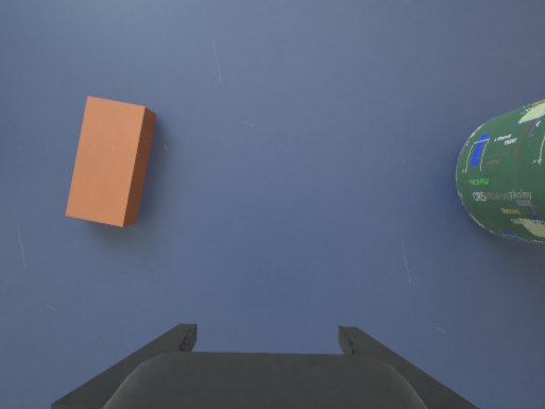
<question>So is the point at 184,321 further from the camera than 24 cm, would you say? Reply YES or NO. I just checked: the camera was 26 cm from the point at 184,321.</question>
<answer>YES</answer>
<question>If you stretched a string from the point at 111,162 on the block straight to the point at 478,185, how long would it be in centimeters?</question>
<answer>Straight line: 24 cm.</answer>
